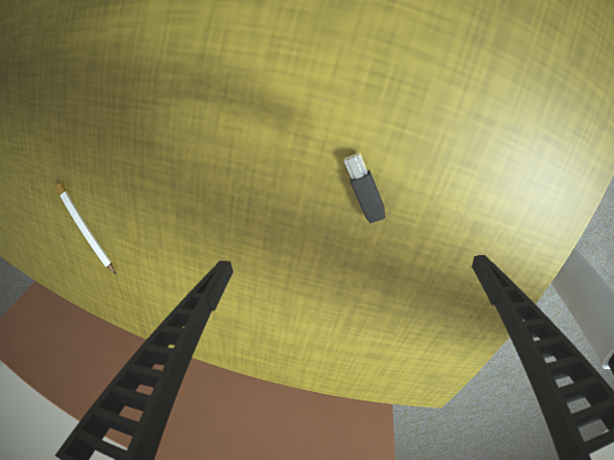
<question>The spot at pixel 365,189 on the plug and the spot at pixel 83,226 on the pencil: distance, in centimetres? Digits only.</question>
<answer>30.8</answer>
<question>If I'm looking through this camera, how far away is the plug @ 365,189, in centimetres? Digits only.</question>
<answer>20.6</answer>
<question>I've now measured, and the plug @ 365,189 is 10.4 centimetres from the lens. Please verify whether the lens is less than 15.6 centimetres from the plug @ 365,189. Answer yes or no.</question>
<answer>Yes.</answer>
